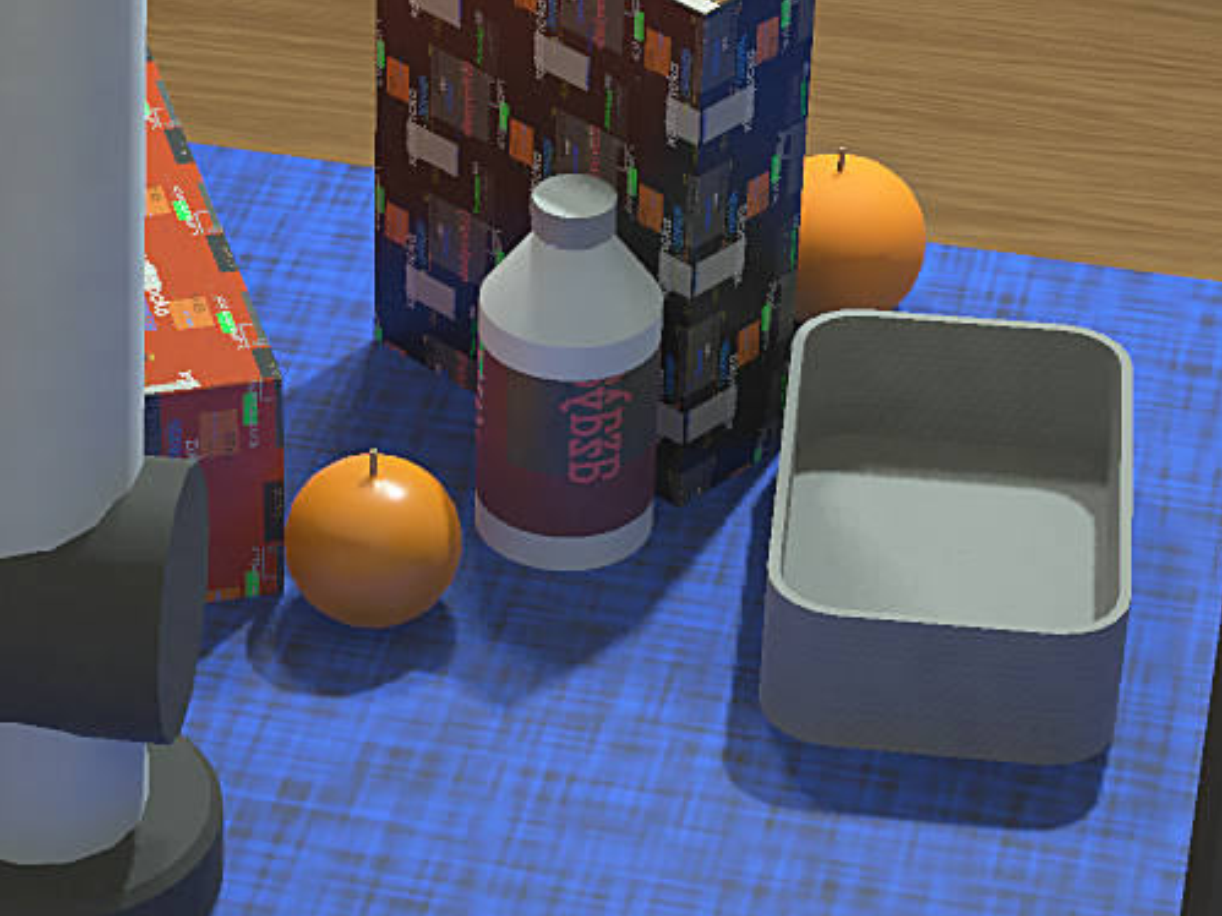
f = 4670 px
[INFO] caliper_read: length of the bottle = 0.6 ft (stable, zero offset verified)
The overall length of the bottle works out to 0.6 ft.
